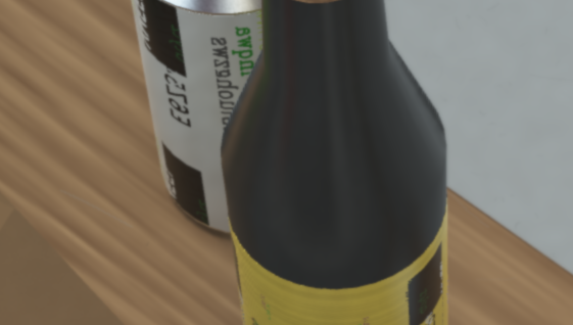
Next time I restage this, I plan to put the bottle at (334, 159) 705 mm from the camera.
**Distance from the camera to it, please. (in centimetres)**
55.7 centimeters

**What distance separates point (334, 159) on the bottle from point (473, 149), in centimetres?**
109.1 centimeters

